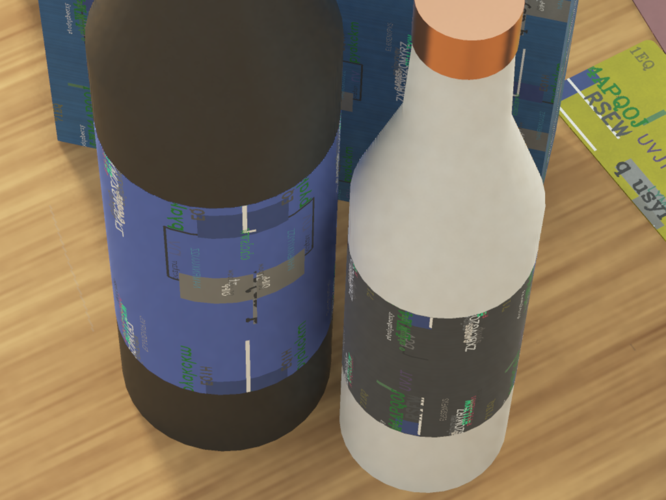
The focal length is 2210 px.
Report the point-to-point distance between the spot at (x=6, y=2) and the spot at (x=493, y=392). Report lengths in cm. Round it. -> 29 centimetres
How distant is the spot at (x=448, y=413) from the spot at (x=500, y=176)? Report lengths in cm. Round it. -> 11 centimetres
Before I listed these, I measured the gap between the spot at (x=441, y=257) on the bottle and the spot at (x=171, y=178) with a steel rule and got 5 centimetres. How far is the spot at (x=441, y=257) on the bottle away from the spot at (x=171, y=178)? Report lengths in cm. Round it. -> 5 centimetres
